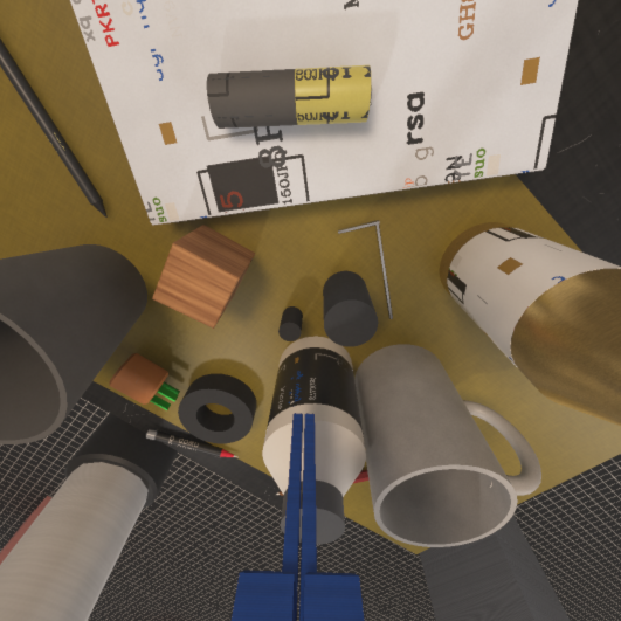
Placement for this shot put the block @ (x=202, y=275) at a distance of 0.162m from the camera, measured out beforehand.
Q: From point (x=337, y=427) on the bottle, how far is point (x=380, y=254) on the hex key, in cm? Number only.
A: 11.1
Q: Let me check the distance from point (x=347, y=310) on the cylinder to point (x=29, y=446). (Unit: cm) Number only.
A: 184.4
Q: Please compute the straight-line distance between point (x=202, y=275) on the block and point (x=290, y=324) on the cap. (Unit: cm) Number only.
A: 6.6
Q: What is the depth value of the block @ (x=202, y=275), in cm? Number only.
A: 16.2
